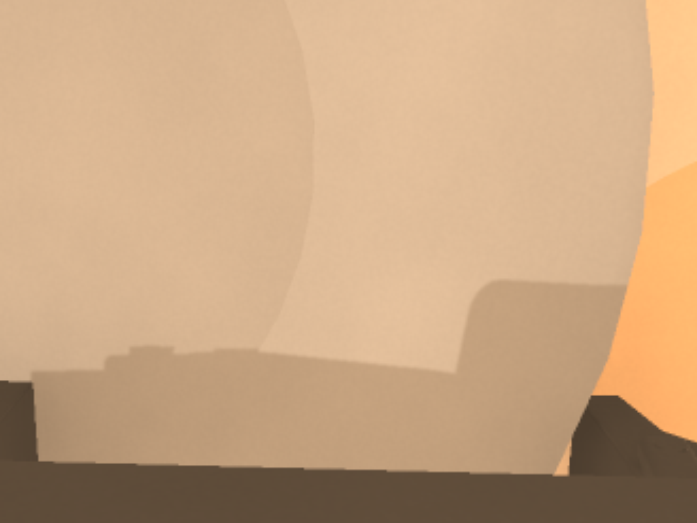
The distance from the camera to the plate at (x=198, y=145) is 131 mm.
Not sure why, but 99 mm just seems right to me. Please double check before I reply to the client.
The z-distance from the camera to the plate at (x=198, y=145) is 131 mm.
